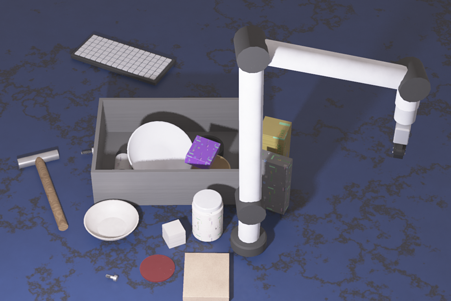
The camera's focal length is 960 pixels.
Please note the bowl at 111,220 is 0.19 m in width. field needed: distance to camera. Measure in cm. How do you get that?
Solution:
Real span = 19.0 cm (your figure)
Endpoints: (83, 220), (138, 220)
Span in pixels = 138 - 83 = 55 px
Distance = focal length * real span / span in pixels = 960 * 19.0 / 55 = 331.6 cm
